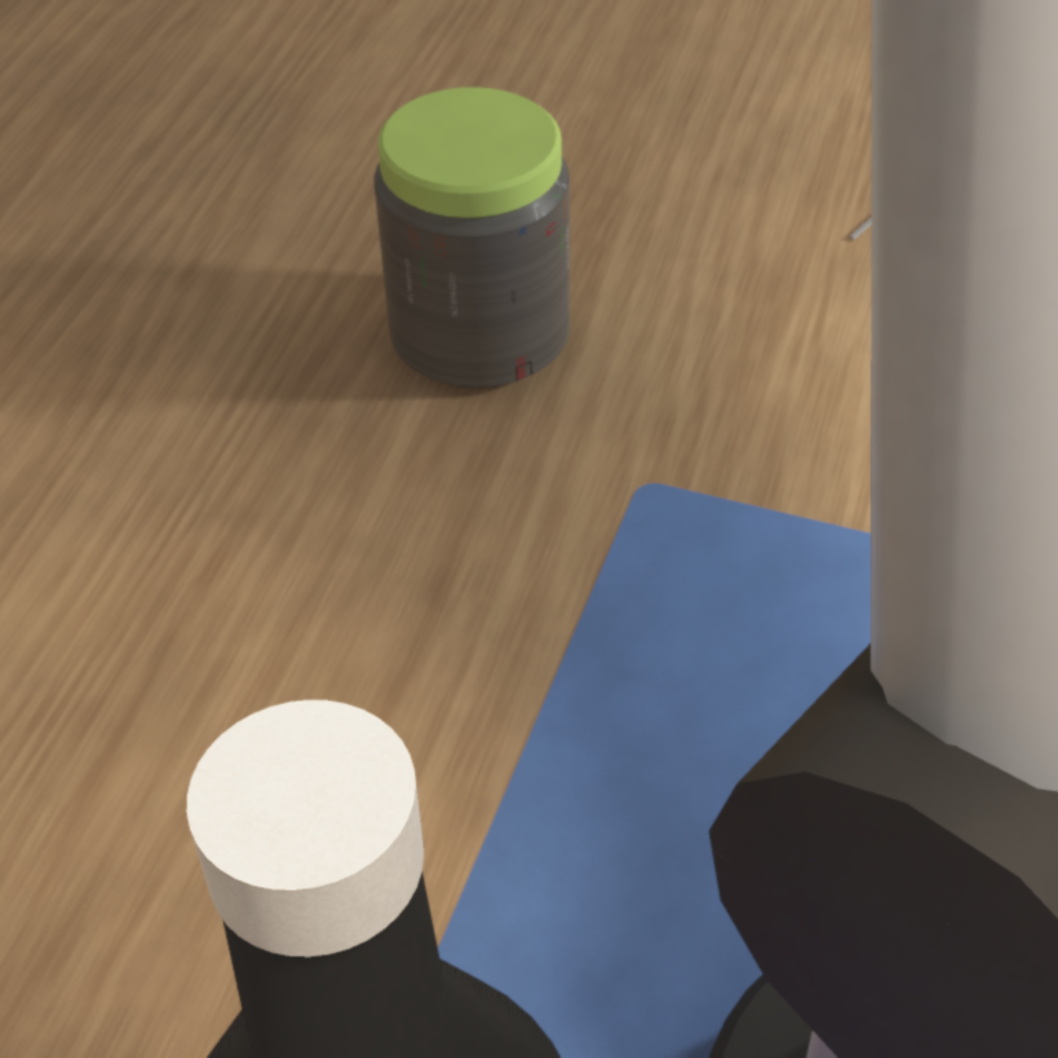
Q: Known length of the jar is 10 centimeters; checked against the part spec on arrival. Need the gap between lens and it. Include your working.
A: Physical size ≈ 10.0 cm, as given
Endpoints: (470, 87), (474, 387)
Apparent size = √((474 − 470)² + (387 − 87)²) = 300 px
Focal length ≈ 1680 px
Distance = focal length × physical size ÷ apparent size = 1680 × 10.0 ÷ 300 = 56.0 cm
